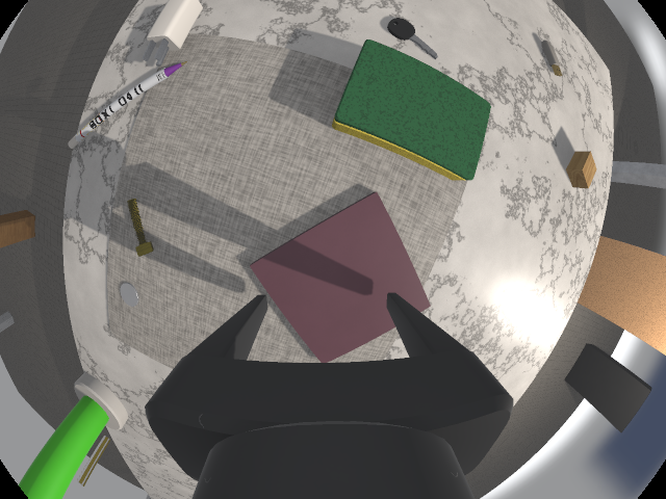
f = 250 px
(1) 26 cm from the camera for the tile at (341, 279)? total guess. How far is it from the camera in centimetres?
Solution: 15.9
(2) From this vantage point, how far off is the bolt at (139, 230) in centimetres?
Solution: 13.8
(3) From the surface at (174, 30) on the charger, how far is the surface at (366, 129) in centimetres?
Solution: 15.6
